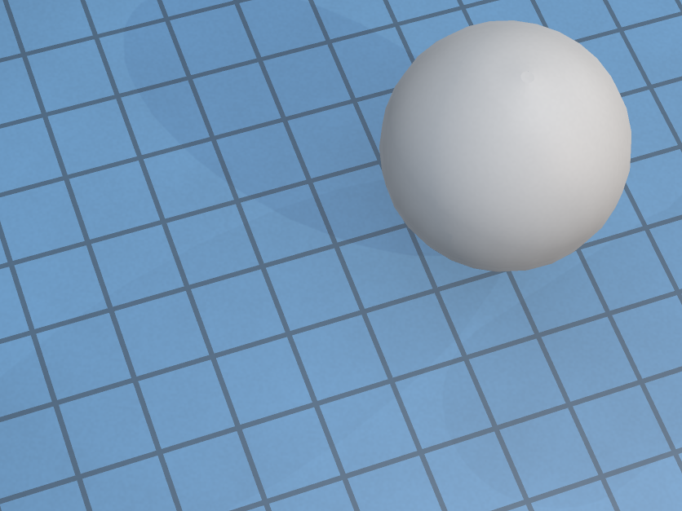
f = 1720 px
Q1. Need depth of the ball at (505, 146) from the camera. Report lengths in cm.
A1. 28.6 cm.

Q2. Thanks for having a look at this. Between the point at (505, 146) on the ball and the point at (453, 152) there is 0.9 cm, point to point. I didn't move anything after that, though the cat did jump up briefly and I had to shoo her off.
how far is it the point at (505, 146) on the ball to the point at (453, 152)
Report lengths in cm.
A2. 0.9 cm.

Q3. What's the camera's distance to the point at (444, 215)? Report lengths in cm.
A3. 29.9 cm.

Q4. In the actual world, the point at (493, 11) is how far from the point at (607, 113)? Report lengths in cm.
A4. 6.5 cm.

